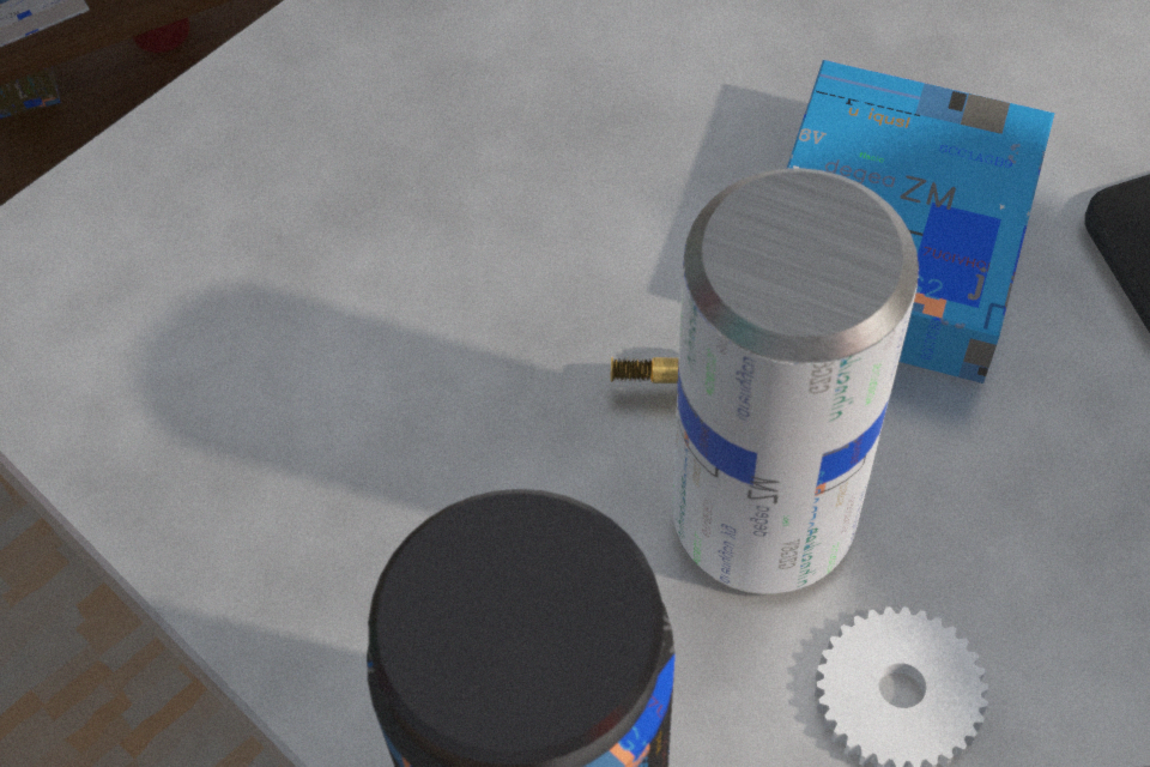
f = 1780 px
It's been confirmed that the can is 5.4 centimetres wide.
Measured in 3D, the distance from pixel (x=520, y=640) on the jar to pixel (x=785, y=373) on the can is 9.3 centimetres.
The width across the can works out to 5.4 centimetres.
